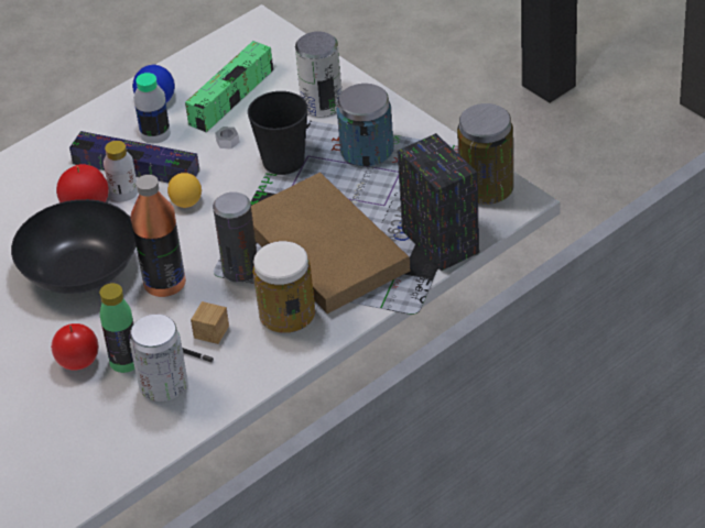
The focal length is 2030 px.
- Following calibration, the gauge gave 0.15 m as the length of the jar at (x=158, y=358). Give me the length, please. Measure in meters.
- It's 0.15 m long.
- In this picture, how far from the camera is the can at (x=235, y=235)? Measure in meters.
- Depth: 3.58 m.
